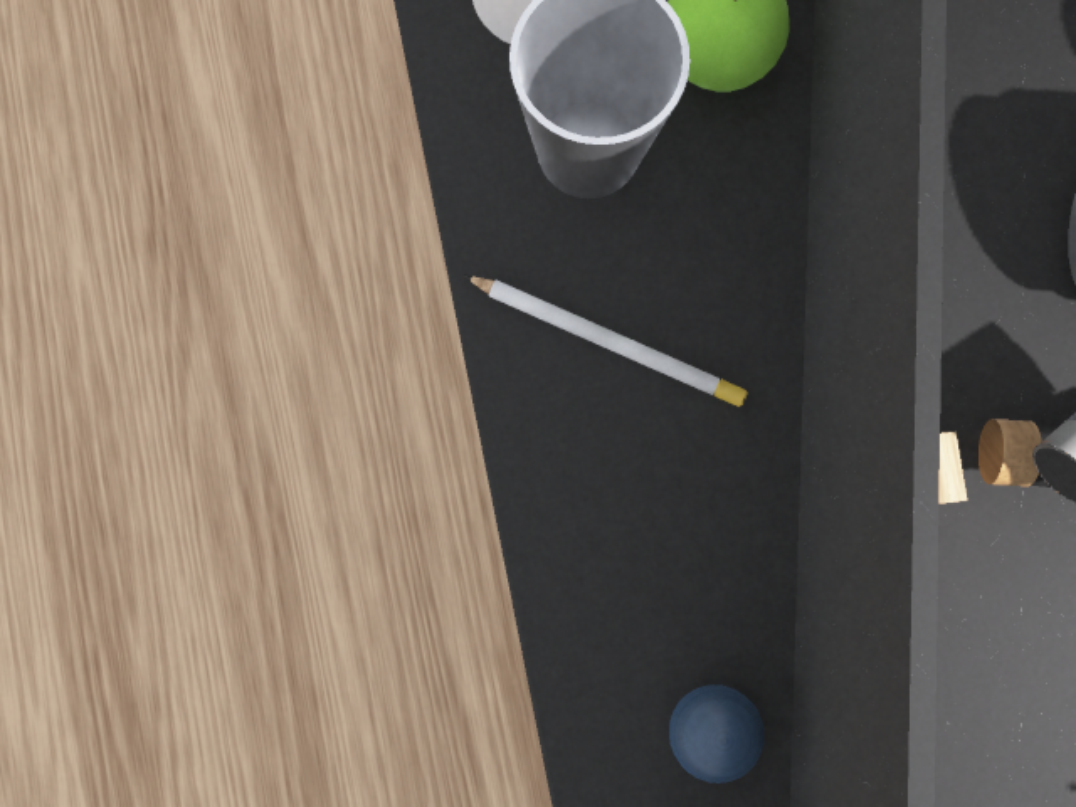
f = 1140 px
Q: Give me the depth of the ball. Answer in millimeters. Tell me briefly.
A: Somewhere near 495 mm.
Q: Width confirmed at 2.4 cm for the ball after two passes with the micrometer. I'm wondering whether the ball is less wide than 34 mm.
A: Yes
